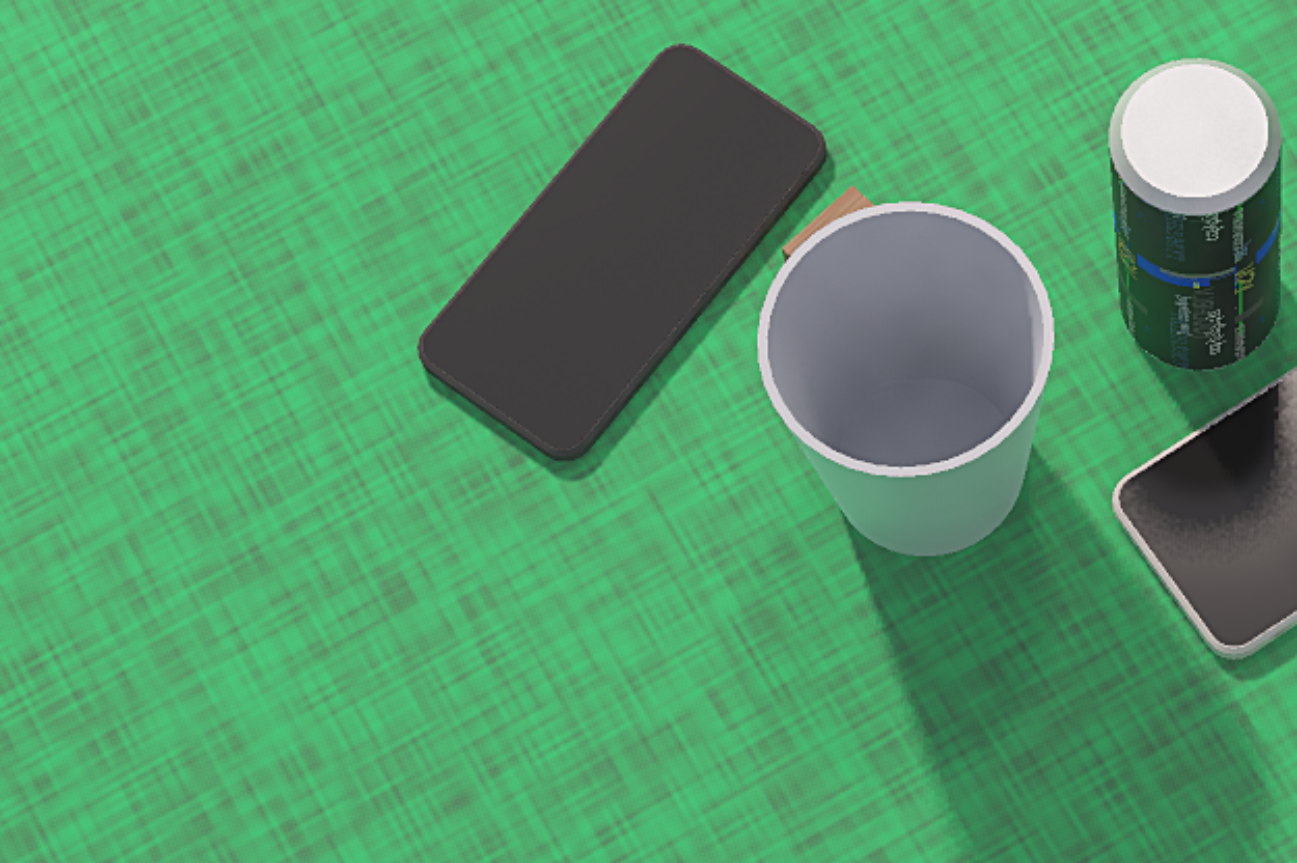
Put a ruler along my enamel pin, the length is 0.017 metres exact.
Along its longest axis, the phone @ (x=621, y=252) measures 0.14 metres.
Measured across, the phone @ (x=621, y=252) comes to 0.07 metres.
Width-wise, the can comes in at 0.05 metres.
